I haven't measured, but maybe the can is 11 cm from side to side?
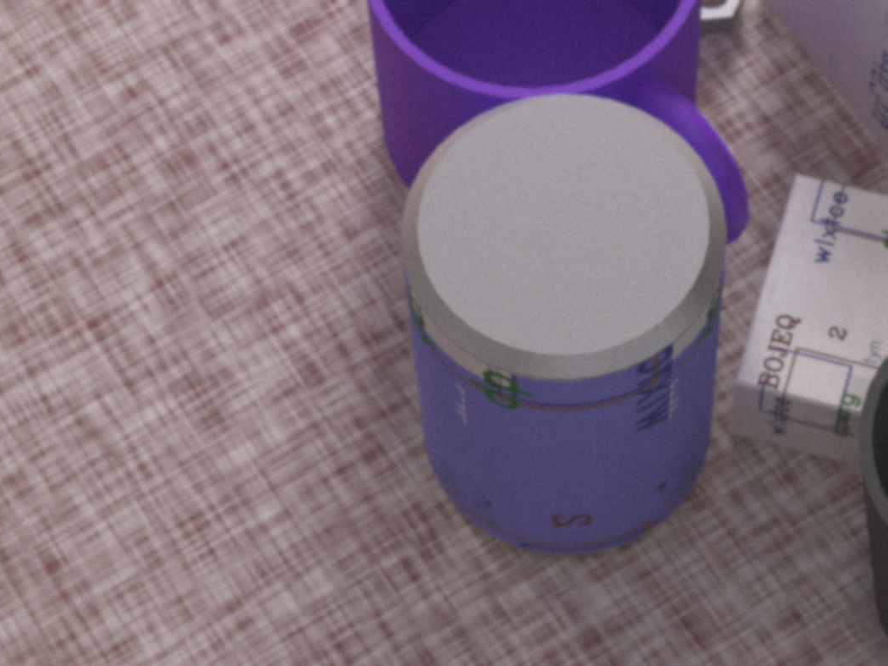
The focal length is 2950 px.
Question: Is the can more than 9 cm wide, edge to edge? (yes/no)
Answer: no

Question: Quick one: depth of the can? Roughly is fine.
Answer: about 66 cm

